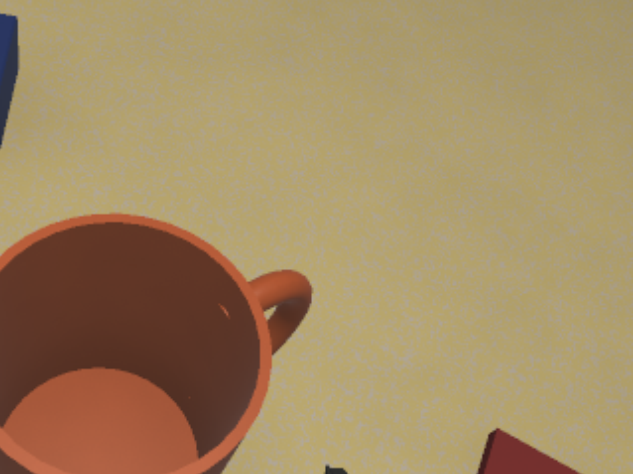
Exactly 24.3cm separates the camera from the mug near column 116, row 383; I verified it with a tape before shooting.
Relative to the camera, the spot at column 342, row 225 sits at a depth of 31.9cm.
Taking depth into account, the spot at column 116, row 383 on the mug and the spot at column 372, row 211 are 13.8cm apart.
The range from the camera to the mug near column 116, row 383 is 24.3cm.
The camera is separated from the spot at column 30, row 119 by 30.1cm.
